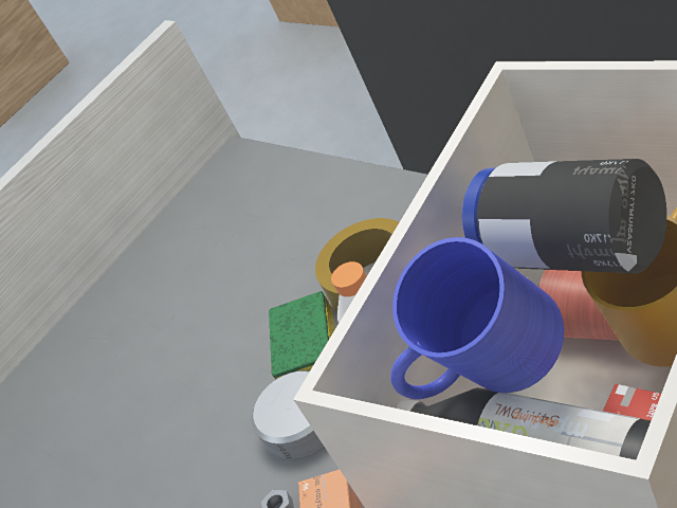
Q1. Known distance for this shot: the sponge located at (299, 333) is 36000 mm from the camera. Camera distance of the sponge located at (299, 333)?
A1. Roughly 1103 mm. The 36000 mm figure must have the wrong number or unit.

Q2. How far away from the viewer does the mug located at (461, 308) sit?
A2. 821 mm.

